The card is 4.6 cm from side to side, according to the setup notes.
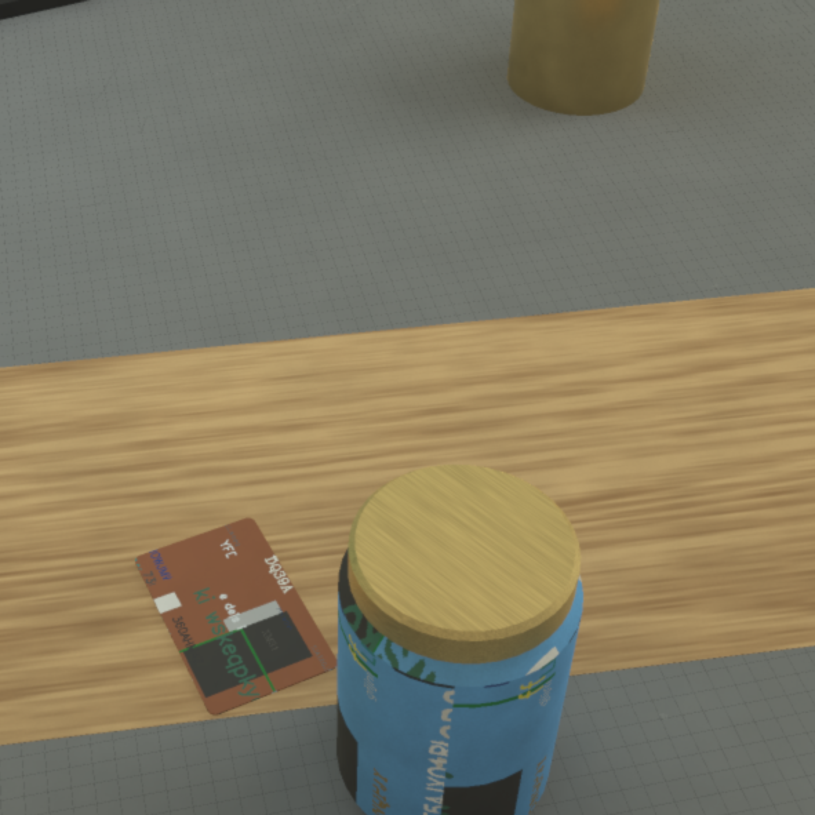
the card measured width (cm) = 4.6
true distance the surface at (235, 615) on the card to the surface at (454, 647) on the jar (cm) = 14.4
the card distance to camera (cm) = 47
